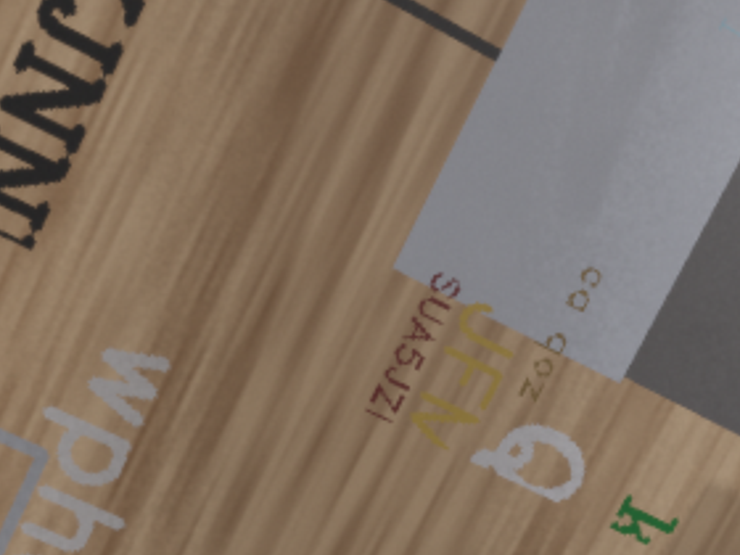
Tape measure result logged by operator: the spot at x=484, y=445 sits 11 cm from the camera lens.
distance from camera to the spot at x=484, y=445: 11 cm
